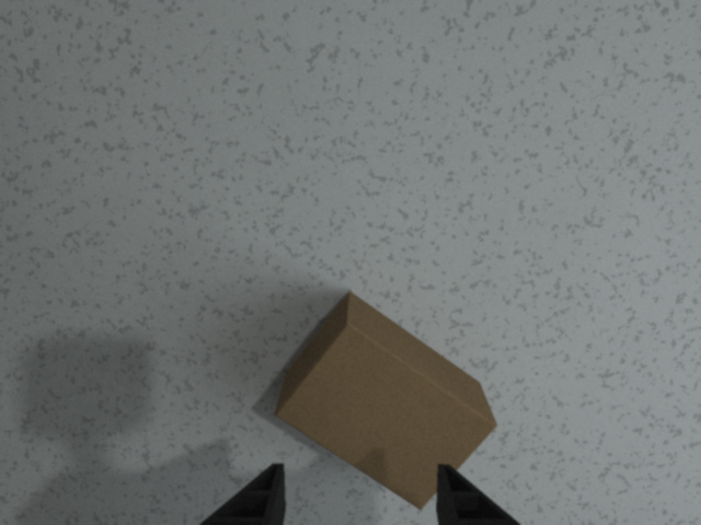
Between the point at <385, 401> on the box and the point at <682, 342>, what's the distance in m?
0.129 m
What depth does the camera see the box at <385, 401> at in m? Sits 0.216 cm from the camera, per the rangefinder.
0.216 cm can't be right. It looks like about 0.216 m.
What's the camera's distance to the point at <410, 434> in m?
0.219 m
